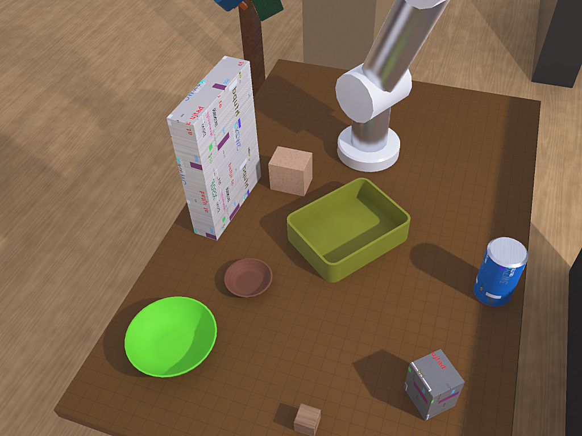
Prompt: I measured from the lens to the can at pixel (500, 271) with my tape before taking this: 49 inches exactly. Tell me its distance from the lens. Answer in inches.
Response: 49 inches

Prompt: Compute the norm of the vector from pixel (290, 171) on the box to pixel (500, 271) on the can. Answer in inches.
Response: 23.9 inches

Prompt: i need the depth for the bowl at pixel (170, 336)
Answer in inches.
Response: 51.7 inches

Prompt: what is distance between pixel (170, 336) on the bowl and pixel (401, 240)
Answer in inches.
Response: 24.6 inches

